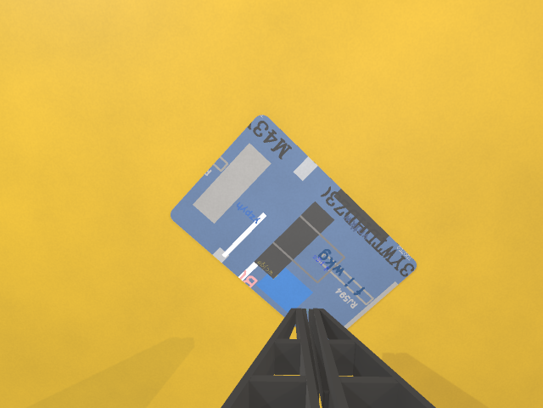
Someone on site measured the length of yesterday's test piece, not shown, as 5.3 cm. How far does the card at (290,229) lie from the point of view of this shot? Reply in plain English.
The depth is 13.5 cm.
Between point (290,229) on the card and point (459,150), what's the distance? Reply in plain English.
Straight line: 6.9 cm.
